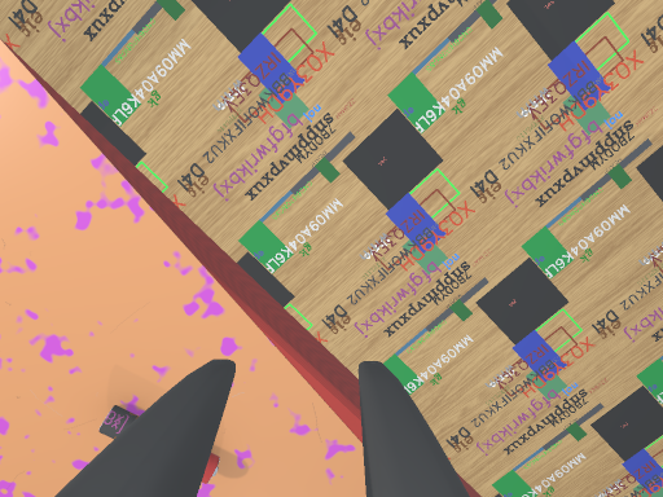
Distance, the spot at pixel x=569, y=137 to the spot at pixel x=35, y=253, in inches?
It's about 35.6 in.
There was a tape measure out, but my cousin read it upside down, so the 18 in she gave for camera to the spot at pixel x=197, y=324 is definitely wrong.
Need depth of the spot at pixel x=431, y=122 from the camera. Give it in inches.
Somewhere near 34.6 in.
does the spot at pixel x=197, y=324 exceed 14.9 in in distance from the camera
no
